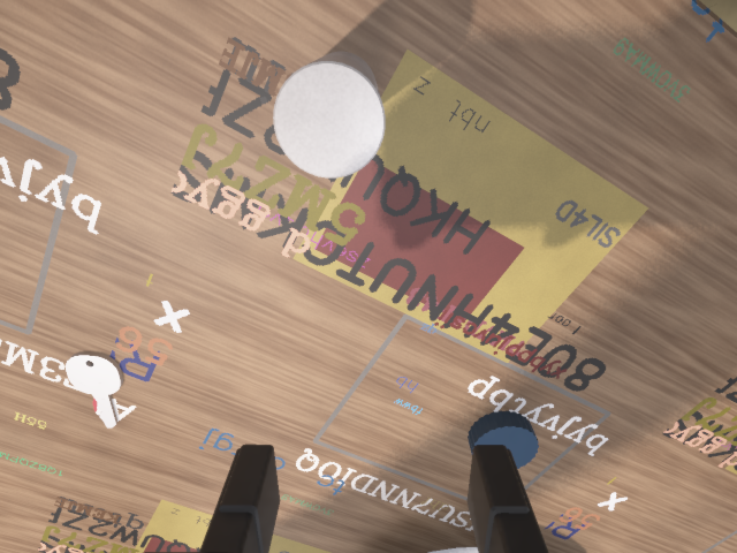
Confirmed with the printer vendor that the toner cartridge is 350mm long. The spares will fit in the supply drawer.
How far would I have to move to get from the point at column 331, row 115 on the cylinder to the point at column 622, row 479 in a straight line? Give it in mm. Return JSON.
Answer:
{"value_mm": 297}
